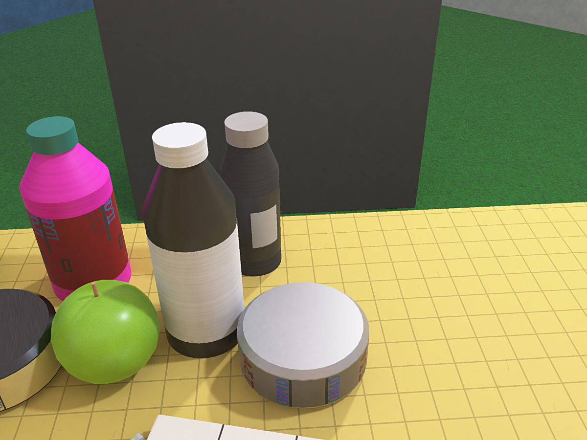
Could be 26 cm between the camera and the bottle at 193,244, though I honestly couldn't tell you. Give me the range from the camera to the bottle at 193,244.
The bottle at 193,244 sits about 35.1 cm away.

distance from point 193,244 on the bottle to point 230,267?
That's roughly 3.6 cm.

